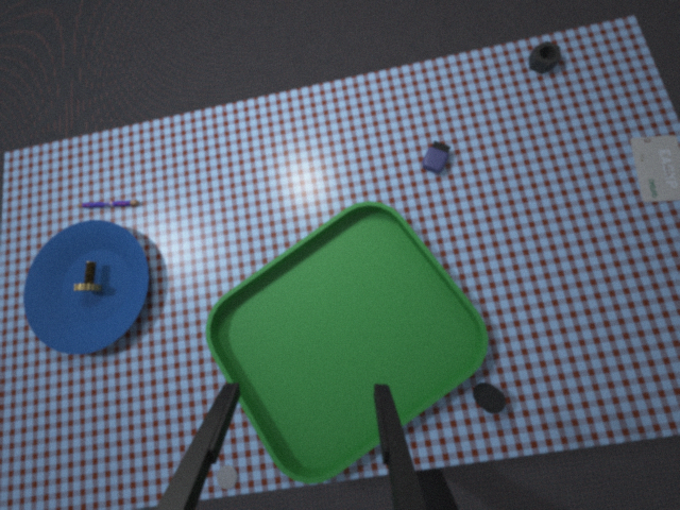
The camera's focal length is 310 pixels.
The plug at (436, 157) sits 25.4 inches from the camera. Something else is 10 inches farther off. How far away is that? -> 35.4 inches
